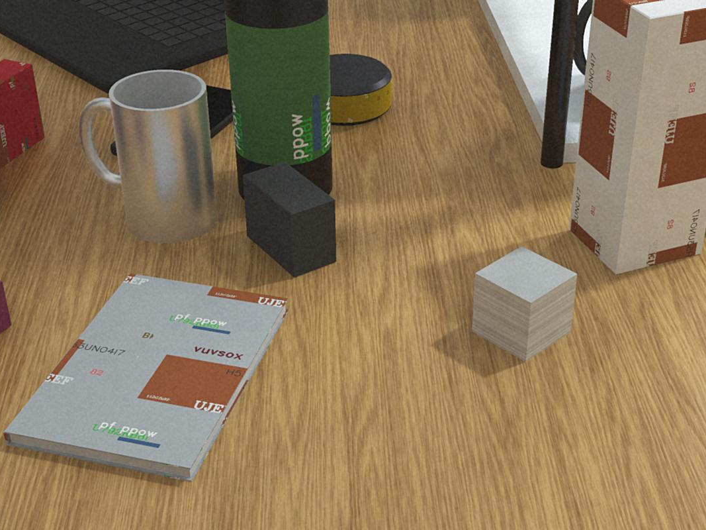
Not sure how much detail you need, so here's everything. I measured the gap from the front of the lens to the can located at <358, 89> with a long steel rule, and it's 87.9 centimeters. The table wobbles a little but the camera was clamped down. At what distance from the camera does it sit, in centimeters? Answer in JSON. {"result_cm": 87.9}
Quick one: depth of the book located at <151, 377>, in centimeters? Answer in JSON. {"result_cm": 63}
